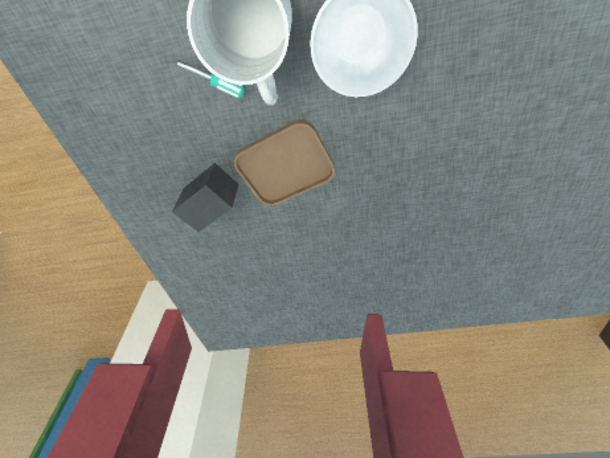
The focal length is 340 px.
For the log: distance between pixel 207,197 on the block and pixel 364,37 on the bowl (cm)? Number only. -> 27
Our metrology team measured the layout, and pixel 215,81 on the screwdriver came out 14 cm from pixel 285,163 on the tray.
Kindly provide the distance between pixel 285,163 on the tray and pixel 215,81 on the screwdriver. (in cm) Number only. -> 14
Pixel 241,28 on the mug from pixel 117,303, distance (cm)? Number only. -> 199
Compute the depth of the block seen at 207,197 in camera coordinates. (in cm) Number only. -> 45
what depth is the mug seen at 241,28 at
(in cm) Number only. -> 37
